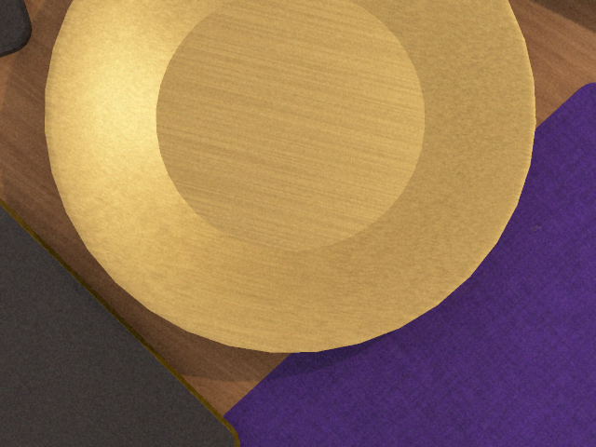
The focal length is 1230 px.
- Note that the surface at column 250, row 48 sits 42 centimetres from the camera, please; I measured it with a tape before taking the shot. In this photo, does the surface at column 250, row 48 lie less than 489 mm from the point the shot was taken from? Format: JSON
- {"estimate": true}
